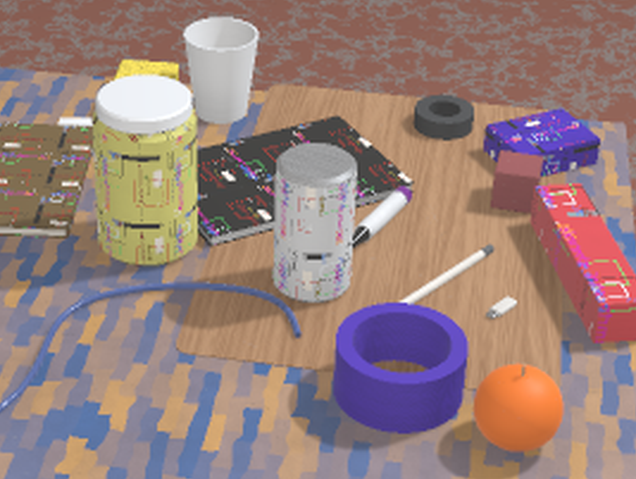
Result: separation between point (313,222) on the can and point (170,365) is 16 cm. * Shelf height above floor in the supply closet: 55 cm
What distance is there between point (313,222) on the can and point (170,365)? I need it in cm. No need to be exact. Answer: It comes to 16 cm.
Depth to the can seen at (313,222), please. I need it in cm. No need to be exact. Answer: The depth is 122 cm.
